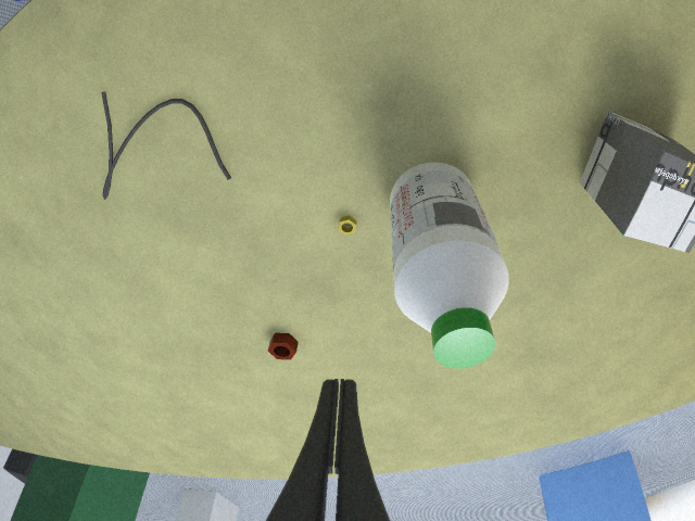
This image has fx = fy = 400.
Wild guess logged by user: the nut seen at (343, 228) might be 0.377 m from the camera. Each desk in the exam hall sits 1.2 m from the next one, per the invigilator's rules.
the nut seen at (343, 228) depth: 0.311 m.
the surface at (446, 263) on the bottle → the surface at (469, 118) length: 0.12 m.
